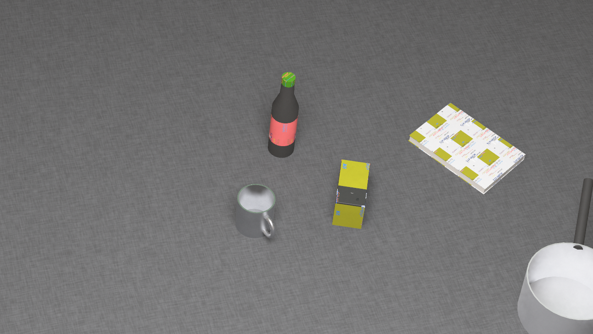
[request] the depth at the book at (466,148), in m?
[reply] 3.49
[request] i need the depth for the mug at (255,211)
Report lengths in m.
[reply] 3.34
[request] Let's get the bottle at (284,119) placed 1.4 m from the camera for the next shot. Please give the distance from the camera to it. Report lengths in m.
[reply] 3.36
